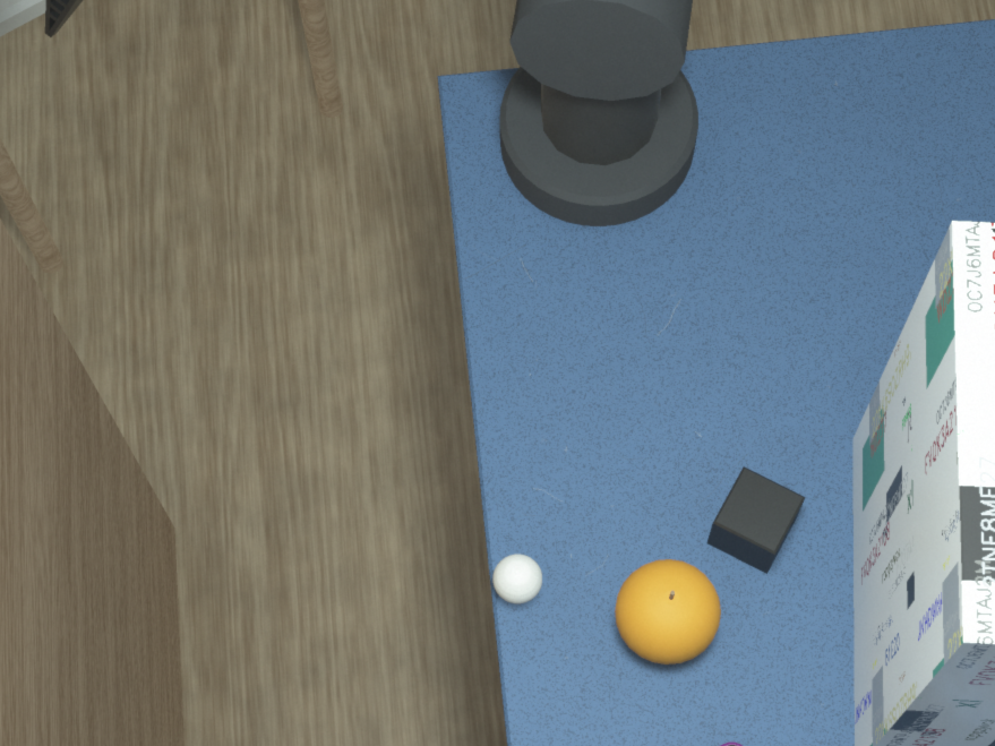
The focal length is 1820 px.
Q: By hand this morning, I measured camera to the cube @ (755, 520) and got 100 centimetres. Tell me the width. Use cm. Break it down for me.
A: Depth = 100.0 cm (from the question)
Edge pixels: (723, 503), (787, 536)
Apparent span = √((787 - 723)² + (536 - 503)²) = 72 px
Physical span = depth × apparent span / focal length = 100.0 × 72 / 1820 = 4.0 cm
